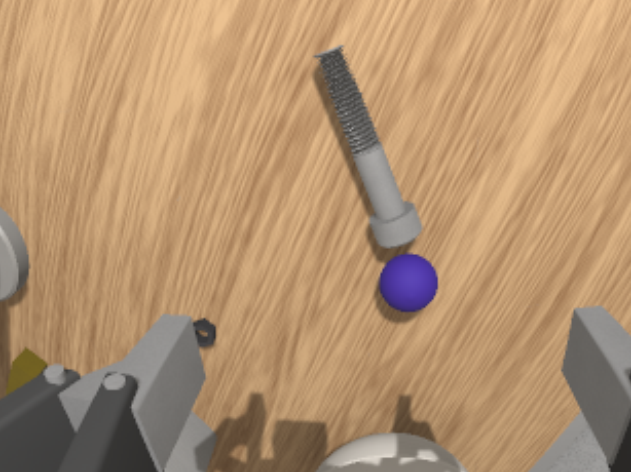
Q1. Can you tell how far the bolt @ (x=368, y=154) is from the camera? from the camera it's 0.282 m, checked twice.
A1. 0.282 m.

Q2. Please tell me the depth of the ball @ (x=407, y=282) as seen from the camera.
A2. The depth is 0.3 m.

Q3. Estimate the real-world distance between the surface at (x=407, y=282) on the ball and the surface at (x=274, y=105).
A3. 0.141 m

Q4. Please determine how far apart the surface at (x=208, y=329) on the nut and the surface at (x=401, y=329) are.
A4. It comes to 0.147 m.

